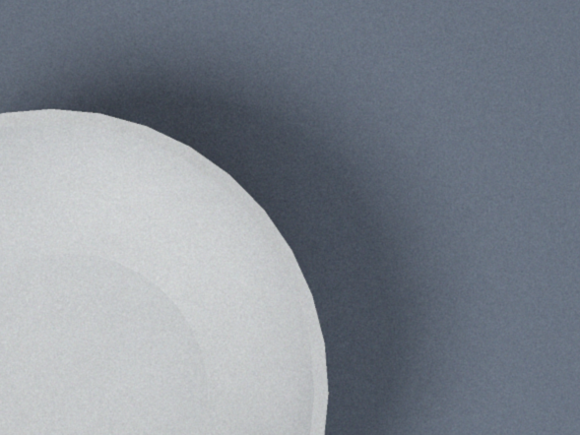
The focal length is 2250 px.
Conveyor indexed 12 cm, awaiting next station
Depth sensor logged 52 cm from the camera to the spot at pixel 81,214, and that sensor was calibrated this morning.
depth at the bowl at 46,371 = 52 cm
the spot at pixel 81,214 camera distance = 52 cm
